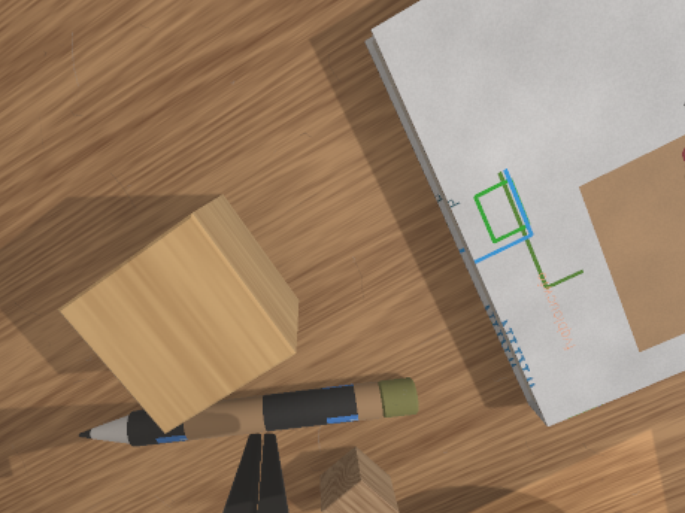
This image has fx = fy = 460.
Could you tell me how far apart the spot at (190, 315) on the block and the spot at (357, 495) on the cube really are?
Between the spot at (190, 315) on the block and the spot at (357, 495) on the cube, the distance is 10.8 cm.

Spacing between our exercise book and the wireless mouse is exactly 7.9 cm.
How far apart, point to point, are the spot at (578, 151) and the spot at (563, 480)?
As the crow flies, the spot at (578, 151) to the spot at (563, 480) is 14.6 cm.

